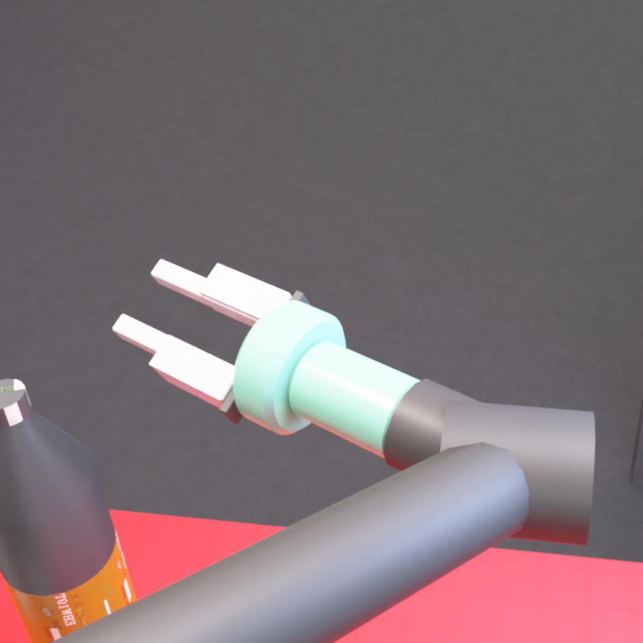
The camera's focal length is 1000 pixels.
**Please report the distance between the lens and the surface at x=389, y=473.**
216.1 centimeters

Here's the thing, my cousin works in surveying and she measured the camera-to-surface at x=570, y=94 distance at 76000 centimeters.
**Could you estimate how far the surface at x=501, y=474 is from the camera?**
51.8 centimeters

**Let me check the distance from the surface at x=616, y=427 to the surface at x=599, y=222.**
84.1 centimeters

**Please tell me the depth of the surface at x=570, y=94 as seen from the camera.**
I think there's been a mix-up: it looks like 350.6 centimeters, not 76000 centimeters.

